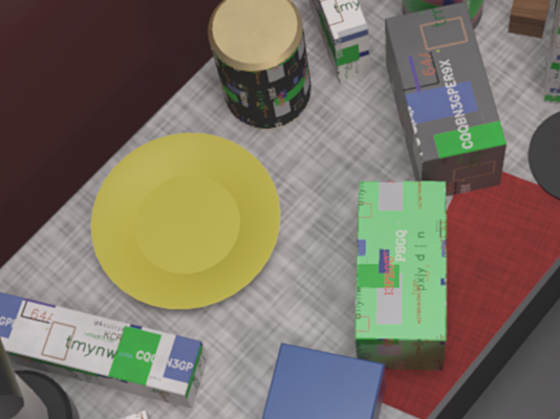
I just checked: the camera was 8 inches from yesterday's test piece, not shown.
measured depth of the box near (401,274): 39 inches.
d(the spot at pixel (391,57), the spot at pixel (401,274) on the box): 8 inches.
